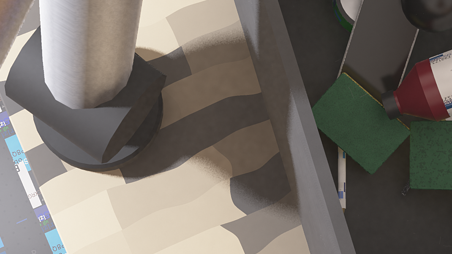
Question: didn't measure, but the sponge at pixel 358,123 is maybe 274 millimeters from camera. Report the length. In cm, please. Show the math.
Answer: Depth ≈ 102.9 cm
Opposite edges: (324, 93), (392, 153)
Apparent size = √((392 - 324)² + (153 - 93)²) = 91 px
Focal length ≈ 950 px
Real size = depth · apparent size / focal length = 102.9 · 91 / 950 = 9.9 cm
